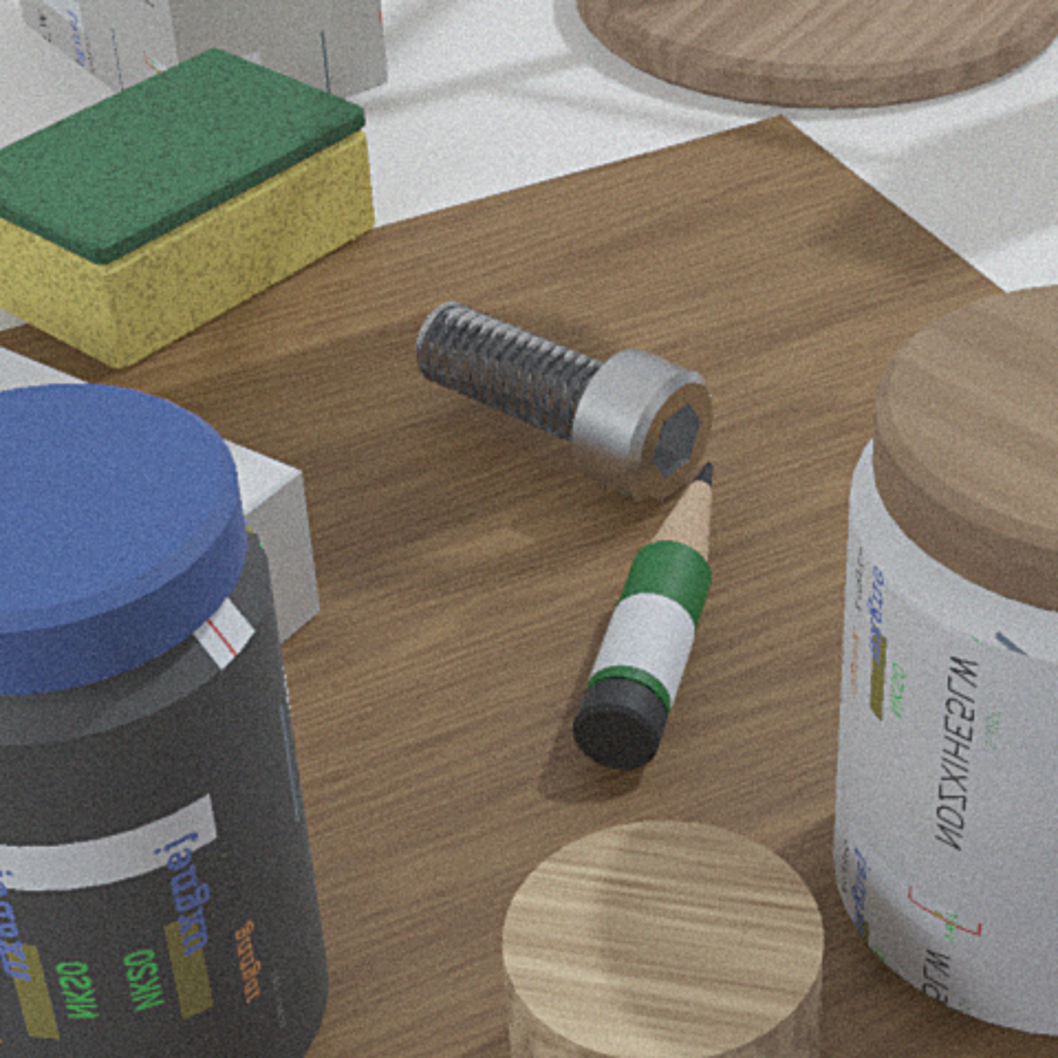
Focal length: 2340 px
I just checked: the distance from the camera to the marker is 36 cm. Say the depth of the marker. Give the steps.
Distance ≈ 36.0 cm, as given
Answer: 36.0 cm
